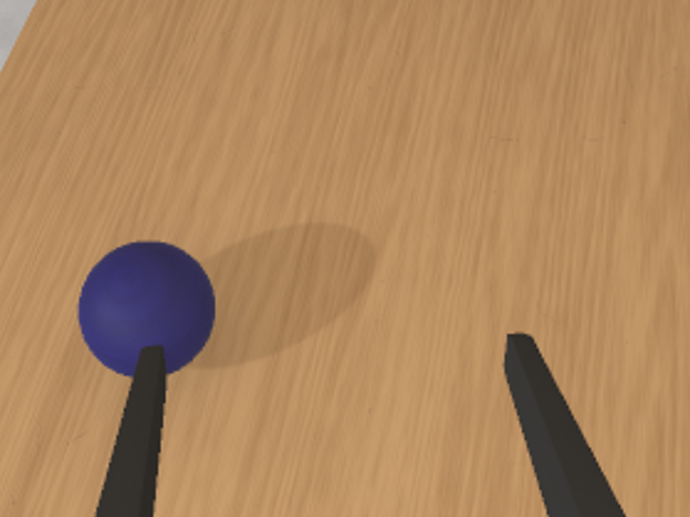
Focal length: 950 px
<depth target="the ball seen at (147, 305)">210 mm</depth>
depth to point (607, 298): 231 mm
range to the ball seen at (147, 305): 210 mm
